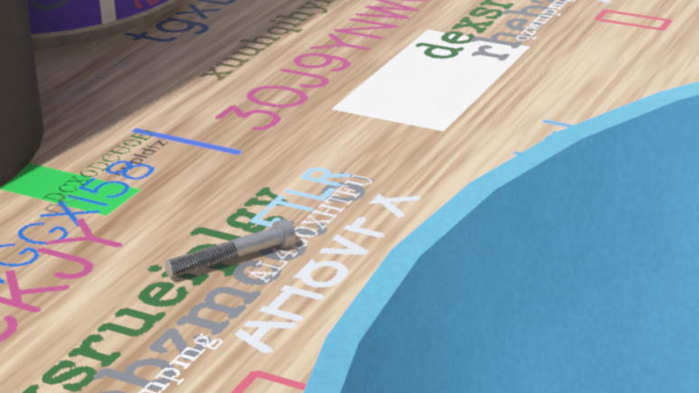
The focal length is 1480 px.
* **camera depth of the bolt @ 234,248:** 23.6 centimetres
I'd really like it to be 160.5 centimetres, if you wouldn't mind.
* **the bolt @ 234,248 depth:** 23.6 centimetres
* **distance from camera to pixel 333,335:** 12.8 centimetres
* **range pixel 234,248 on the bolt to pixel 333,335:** 10.9 centimetres
